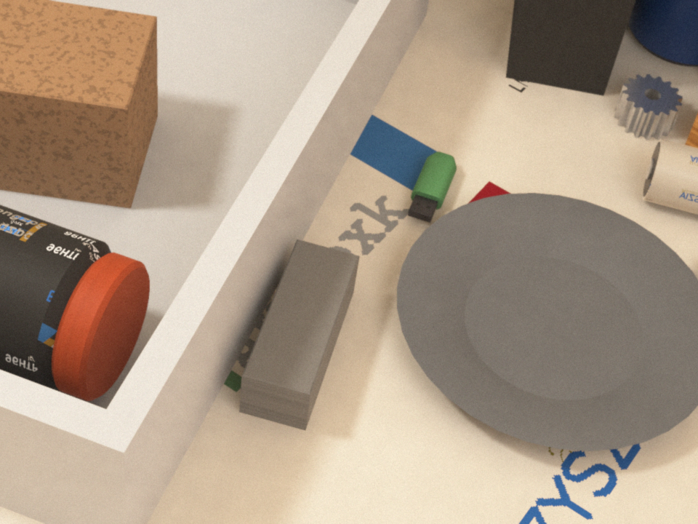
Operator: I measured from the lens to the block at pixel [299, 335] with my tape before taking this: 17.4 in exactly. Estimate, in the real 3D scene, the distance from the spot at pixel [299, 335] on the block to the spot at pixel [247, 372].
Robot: about 0.9 in
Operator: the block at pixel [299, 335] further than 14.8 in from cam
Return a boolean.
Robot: true
